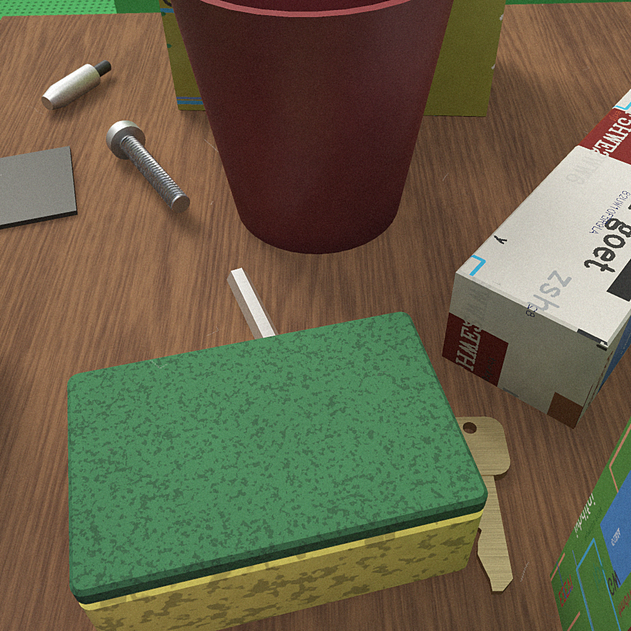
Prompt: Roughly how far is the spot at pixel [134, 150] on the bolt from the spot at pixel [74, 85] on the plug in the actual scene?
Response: about 2.6 inches

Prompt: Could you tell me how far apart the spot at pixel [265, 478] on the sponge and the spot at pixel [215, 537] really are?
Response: about 0.7 inches

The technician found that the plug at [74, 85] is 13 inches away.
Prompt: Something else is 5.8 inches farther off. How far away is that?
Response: 18.8 inches

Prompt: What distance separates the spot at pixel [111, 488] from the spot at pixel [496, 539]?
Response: about 3.8 inches

